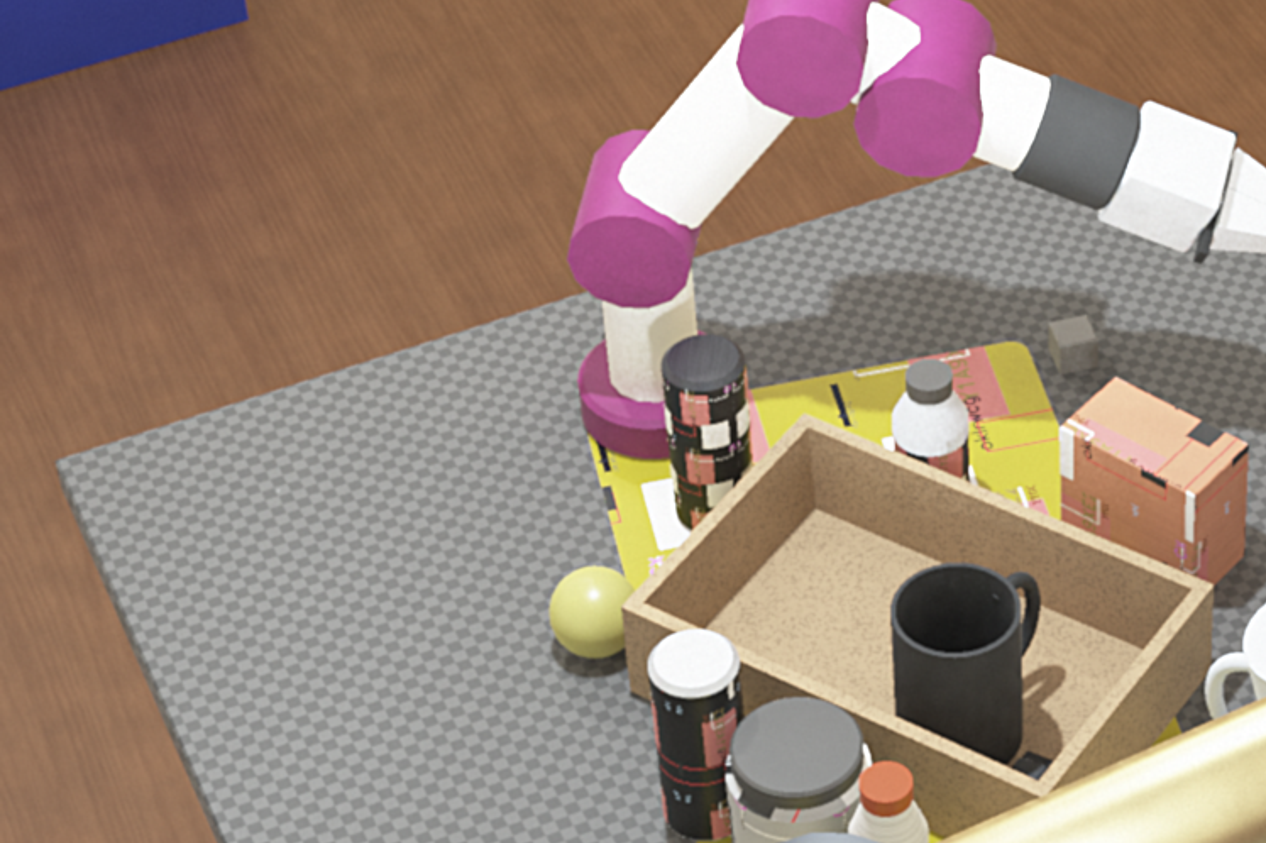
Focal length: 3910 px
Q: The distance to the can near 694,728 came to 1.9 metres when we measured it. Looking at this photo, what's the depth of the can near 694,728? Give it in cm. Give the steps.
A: Depth ≈ 190.0 cm (as stated)
No estimate is needed, so the answer is 190.0 cm.
